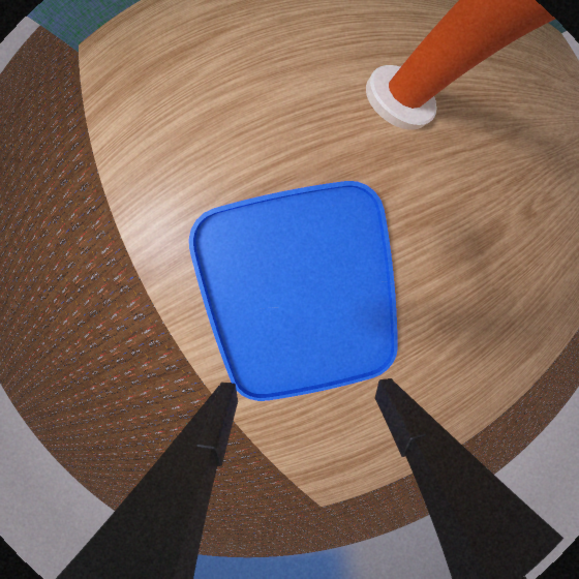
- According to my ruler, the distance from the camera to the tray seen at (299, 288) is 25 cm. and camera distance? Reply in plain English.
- The depth of the tray seen at (299, 288) is 25 cm.
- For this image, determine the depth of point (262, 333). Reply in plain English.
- The camera is separated from point (262, 333) by 26.1 cm.
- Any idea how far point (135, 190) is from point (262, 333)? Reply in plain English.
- Straight-line distance, point (135, 190) to point (262, 333): 22.6 cm.
